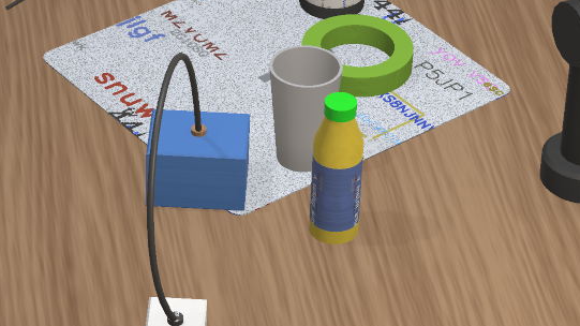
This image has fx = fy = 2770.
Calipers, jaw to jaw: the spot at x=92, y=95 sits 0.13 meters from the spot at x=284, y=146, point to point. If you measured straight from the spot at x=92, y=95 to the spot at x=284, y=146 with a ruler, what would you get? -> 0.13 meters
